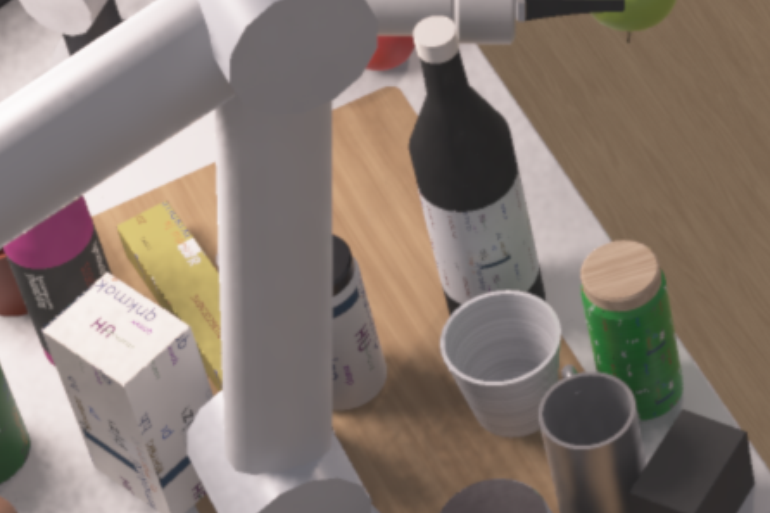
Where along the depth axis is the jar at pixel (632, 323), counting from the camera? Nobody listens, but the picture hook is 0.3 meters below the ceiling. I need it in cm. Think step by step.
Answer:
Real span ≈ 6.0 cm
Endpoints: (591, 338), (672, 322)
Apparent span = sqrt((672 - 591)^2 + (338 - 322)^2) = 83 px
Focal length ≈ 3530 px
Distance from the camera = focal length * real span / apparent span = 3530 * 6.0 / 83 = 255.2 cm
